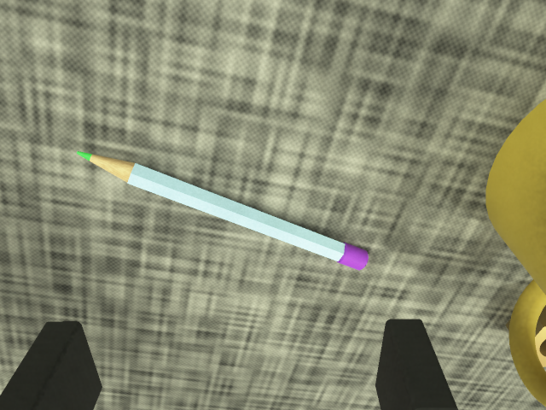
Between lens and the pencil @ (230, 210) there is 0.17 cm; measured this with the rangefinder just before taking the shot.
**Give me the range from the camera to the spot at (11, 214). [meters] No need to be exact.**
0.18 m

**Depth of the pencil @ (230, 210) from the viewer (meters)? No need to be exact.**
It looks closer to 0.17 m, so I'd double-check that 0.17 cm.

